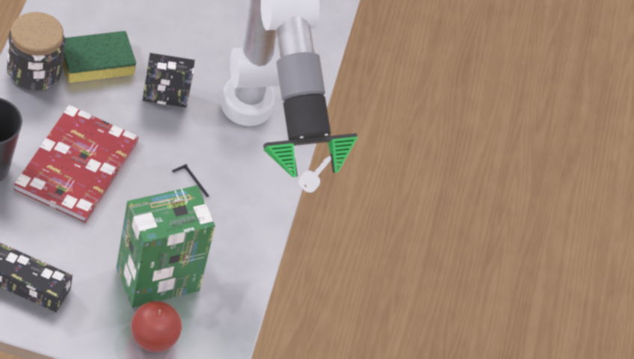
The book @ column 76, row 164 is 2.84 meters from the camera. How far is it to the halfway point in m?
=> 1.42 meters
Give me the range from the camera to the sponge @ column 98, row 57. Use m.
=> 2.96 meters
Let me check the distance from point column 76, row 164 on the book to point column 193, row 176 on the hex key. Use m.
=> 0.2 meters
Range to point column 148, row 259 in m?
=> 2.61 meters
